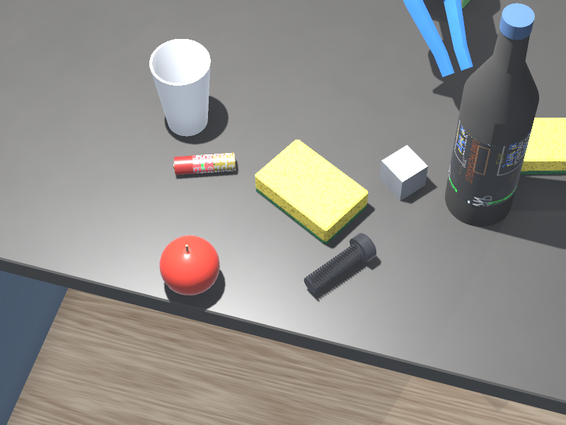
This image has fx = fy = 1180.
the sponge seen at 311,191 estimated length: 5 inches
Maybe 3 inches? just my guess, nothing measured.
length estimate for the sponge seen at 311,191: 5 inches
